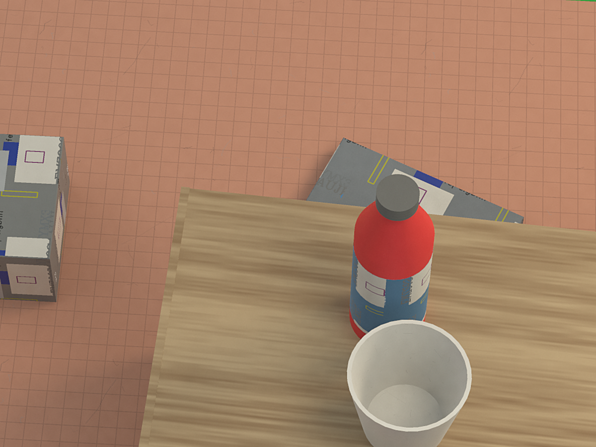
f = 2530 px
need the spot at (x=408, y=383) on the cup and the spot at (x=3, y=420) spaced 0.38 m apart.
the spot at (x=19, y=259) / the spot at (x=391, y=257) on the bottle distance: 0.47 m
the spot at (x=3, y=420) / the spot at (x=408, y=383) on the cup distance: 0.43 m
